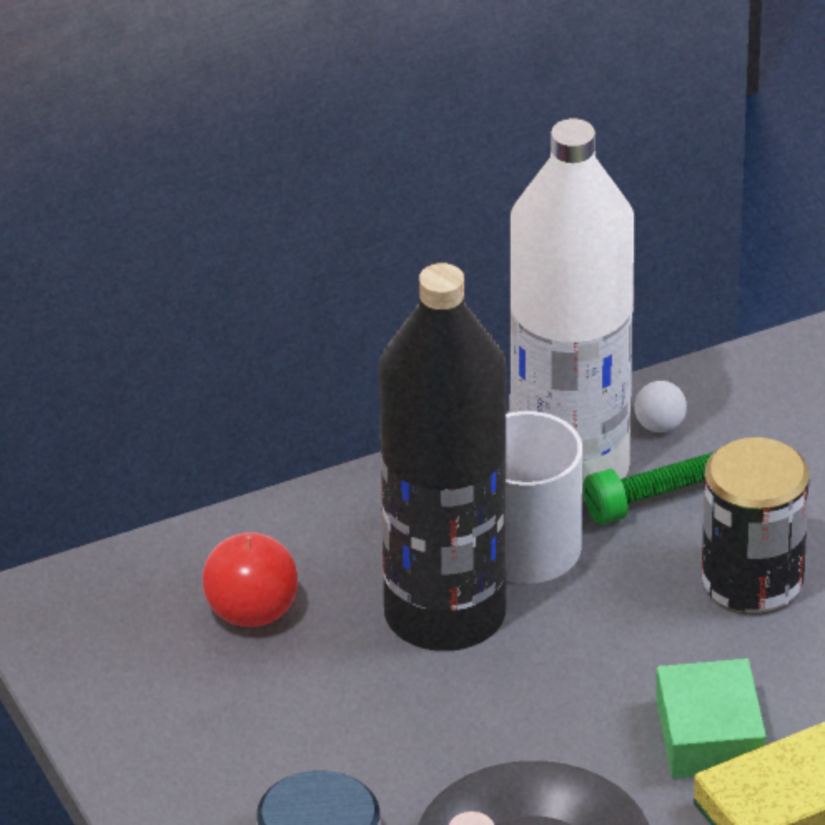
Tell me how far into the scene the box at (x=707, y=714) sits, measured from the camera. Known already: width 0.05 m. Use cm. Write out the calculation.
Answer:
True size ~ 5.0 cm (as stated)
Endpoints: (661, 724), (757, 704)
Apparent size = sqrt((757 - 661)**2 + (724 - 704)**2) = 98 px
Focal length ~ 5810 px
Distance from the camera = focal length * true size / apparent size = 5810 * 5.0 / 98 = 296.4 cm
